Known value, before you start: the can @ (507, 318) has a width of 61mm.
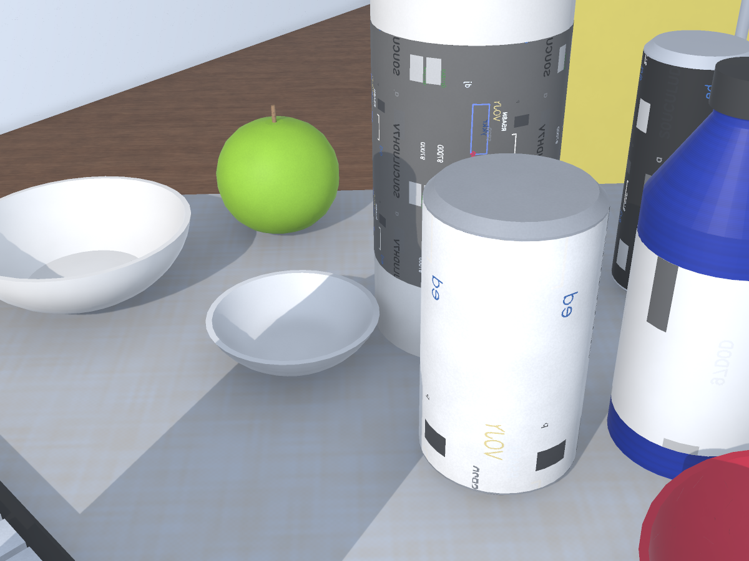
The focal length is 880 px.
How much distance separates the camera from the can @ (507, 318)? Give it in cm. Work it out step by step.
Actual size = 6.1 cm (your figure)
Edge pixels: (421, 322), (593, 325)
Apparent size = sqrt((593 - 421)^2 + (325 - 322)^2) = 172 px
Distance = focal length * actual size / apparent size = 880 * 6.1 / 172 = 31.2 cm
